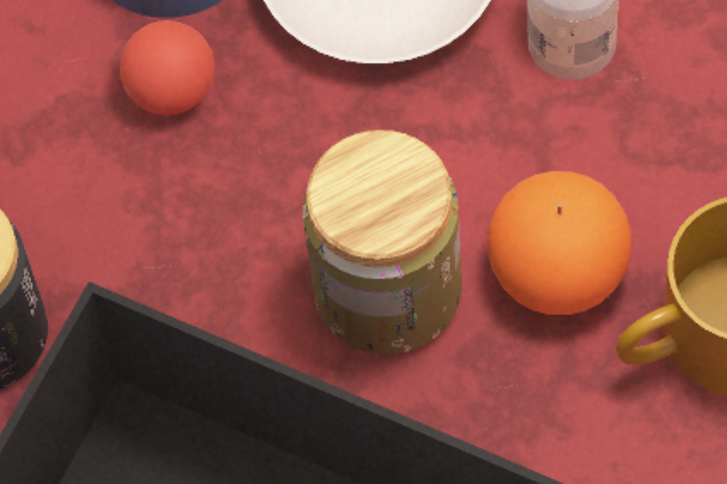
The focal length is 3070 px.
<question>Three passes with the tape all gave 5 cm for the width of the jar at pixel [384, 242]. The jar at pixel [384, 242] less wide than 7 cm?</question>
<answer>yes</answer>
